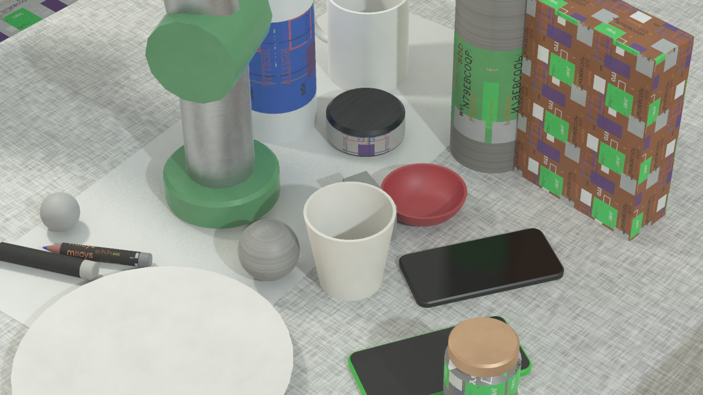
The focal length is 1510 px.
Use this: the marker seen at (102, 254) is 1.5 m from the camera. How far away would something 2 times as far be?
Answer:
3 m.
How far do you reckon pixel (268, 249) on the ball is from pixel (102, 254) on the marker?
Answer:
0.18 m.
